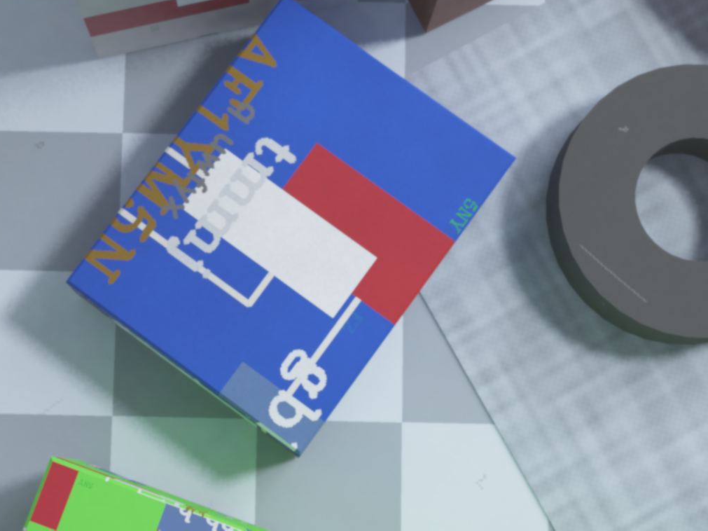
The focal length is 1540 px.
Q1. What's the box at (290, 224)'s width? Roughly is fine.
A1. roughly 7 centimetres

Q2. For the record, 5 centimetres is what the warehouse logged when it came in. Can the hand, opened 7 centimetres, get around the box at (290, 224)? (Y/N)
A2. Y

